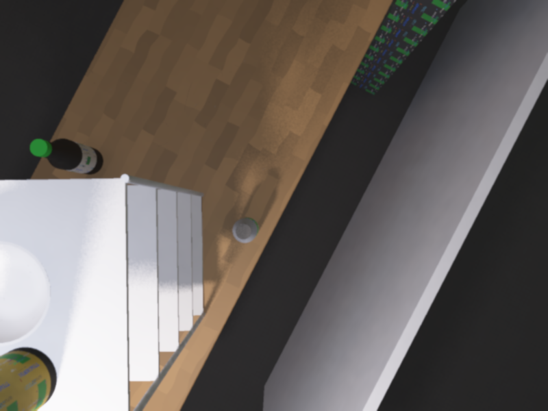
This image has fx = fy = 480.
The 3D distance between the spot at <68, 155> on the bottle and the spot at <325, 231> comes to 116.1 centimeters.
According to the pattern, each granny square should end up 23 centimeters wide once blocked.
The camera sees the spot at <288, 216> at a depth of 188.7 centimeters.
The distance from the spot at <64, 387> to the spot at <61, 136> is 69.5 centimeters.
